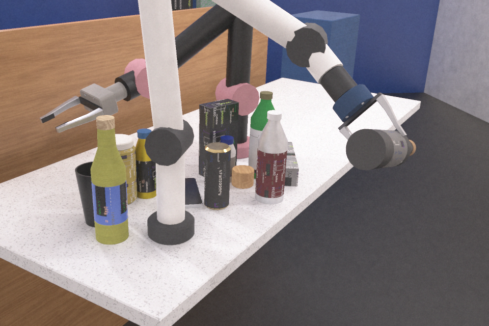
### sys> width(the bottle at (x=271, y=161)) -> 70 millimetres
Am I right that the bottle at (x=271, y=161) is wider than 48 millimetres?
yes

